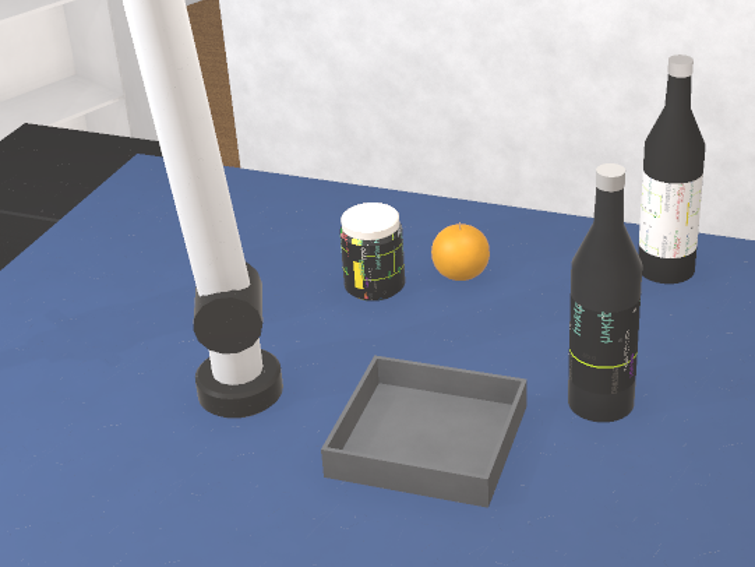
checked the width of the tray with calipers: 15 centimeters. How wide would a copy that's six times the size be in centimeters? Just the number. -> 90
